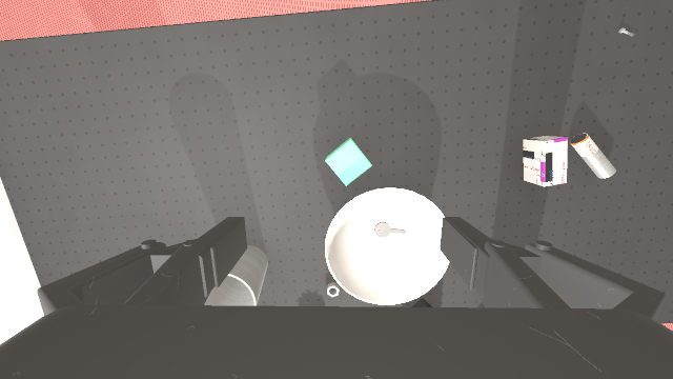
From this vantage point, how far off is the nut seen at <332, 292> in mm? Roughly 457 millimetres from the viewpoint.
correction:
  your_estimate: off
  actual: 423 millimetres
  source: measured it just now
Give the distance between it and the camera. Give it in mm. Based on your figure, 423 millimetres.
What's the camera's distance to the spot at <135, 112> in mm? It's 368 millimetres away.
